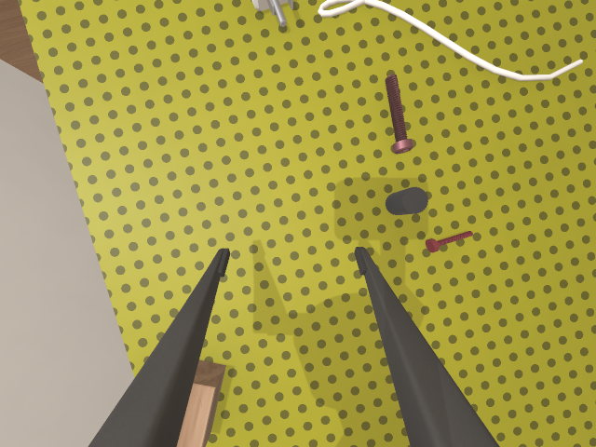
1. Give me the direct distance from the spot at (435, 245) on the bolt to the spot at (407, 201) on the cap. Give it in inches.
1.6 inches
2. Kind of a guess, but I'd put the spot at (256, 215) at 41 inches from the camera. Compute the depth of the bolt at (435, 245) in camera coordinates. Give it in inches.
5.7 inches
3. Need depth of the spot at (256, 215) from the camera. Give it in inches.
6 inches
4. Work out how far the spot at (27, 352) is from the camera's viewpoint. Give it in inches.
9.7 inches
